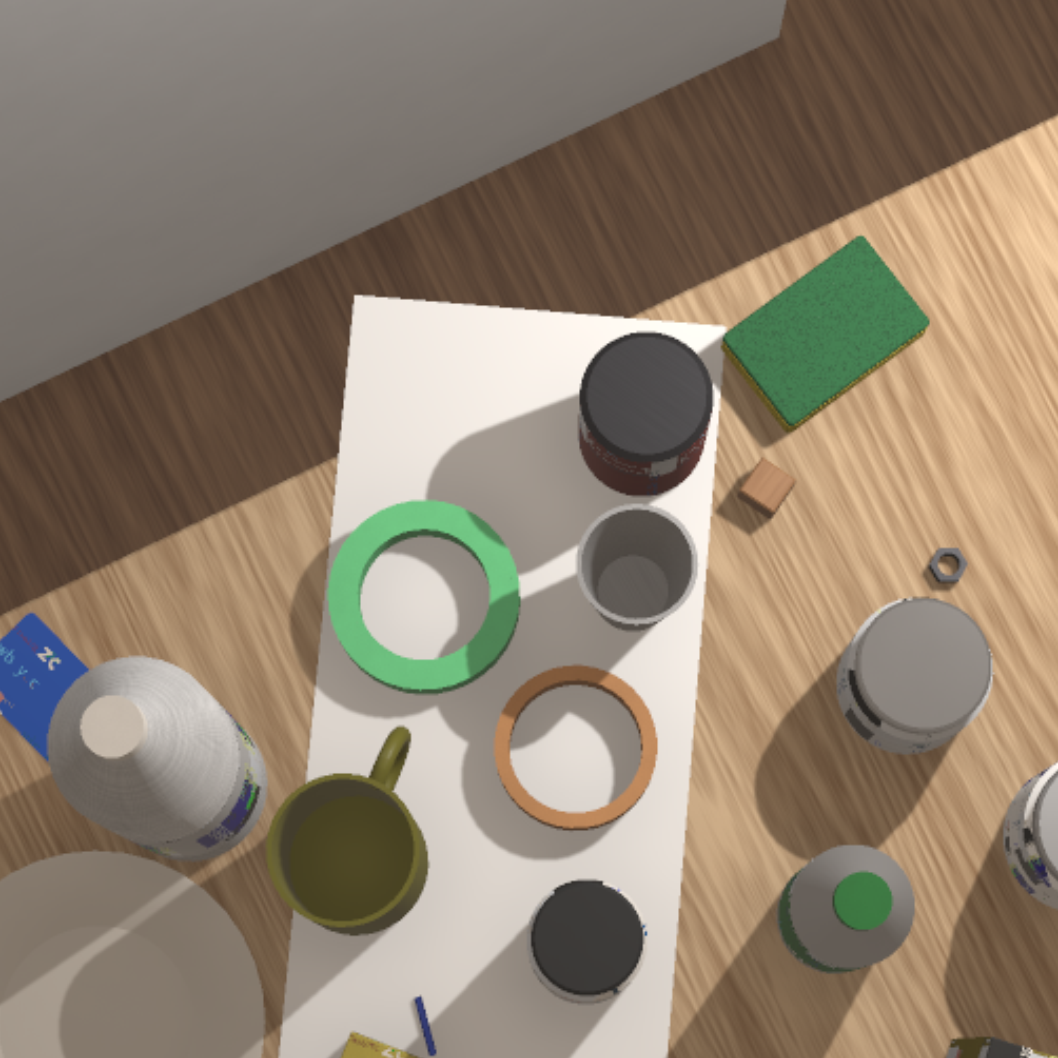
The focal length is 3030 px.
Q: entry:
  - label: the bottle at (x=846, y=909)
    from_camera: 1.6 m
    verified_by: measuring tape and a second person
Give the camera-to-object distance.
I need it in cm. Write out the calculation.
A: Distance = 160.0 cm (your figure)
So the depth is 160.0 cm.
